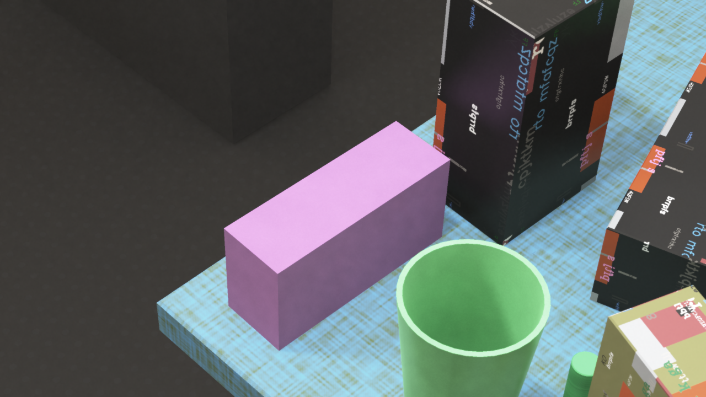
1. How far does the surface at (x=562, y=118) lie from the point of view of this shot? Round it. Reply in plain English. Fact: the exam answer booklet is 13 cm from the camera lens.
The depth at the surface at (x=562, y=118) is 81 cm.
